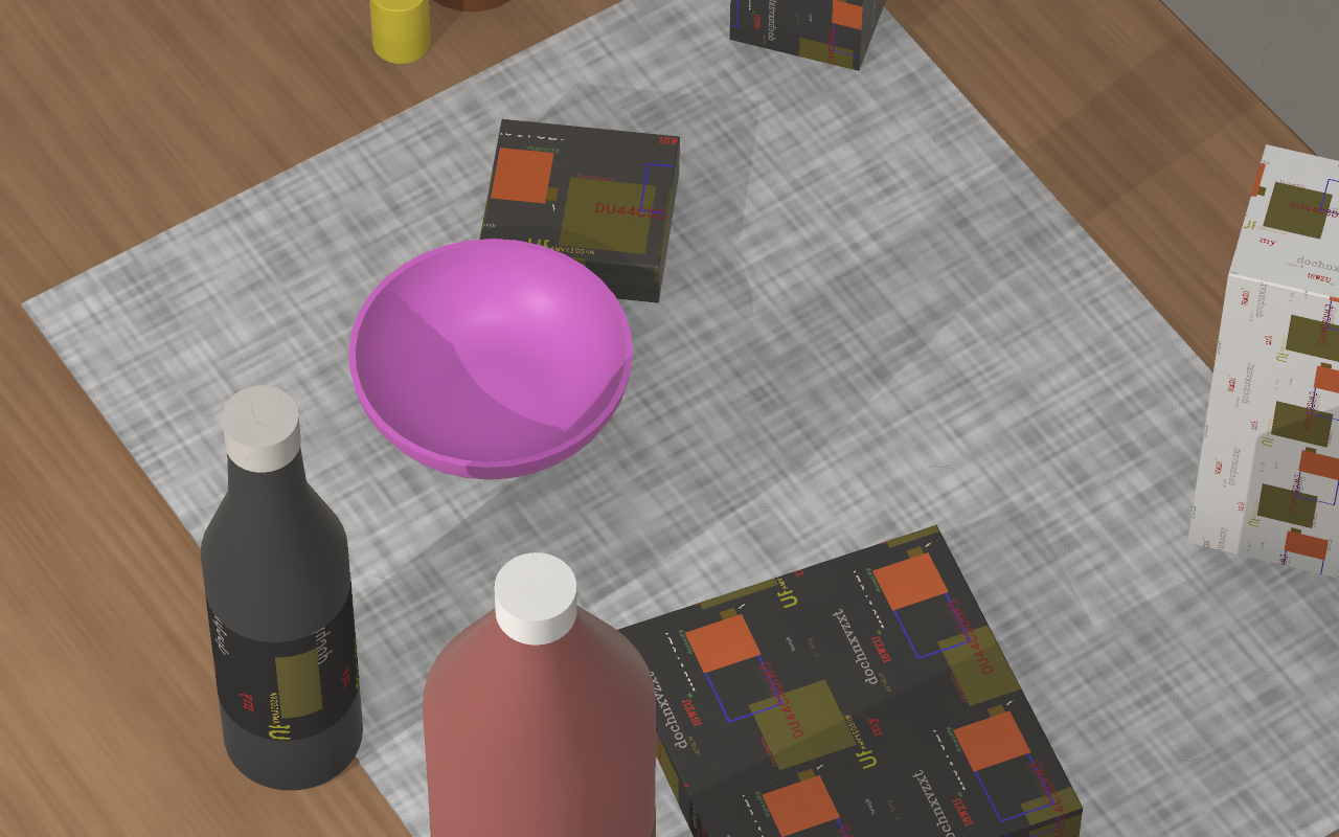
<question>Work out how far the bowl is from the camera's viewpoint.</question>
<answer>2.31 meters</answer>
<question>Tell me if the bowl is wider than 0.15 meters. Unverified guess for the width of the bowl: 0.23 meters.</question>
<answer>Nope</answer>
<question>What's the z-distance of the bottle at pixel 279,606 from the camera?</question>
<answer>2.07 meters</answer>
